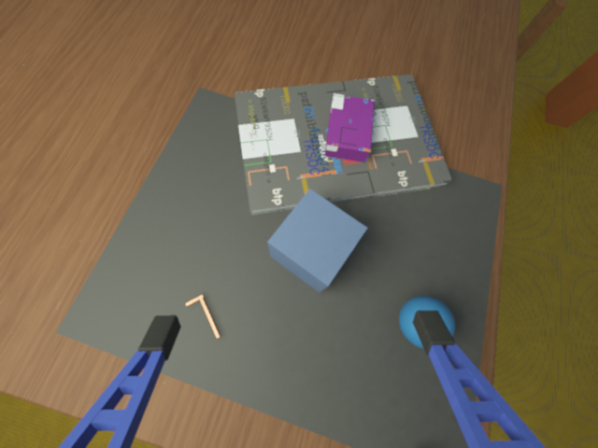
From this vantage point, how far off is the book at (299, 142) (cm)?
29.9 cm
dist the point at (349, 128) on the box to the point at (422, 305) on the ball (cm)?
17.7 cm
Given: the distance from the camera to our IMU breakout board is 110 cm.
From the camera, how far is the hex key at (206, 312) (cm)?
24.8 cm
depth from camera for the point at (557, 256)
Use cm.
113.8 cm
